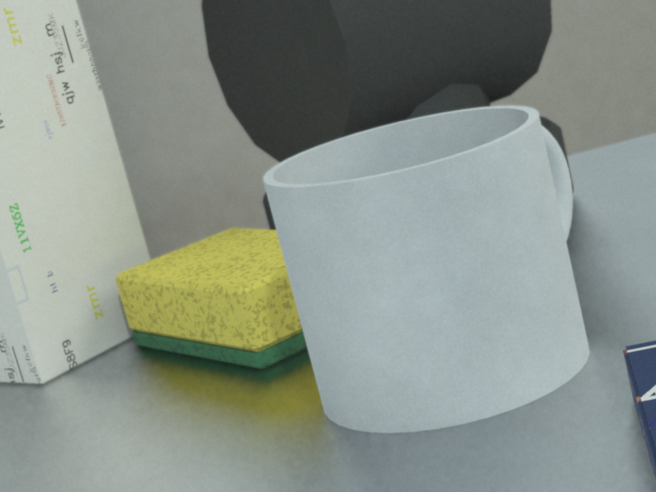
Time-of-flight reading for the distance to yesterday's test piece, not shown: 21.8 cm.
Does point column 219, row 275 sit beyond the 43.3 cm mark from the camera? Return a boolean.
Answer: true
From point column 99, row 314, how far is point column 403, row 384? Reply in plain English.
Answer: Taking depth into account, point column 99, row 314 and point column 403, row 384 are 20.5 cm apart.
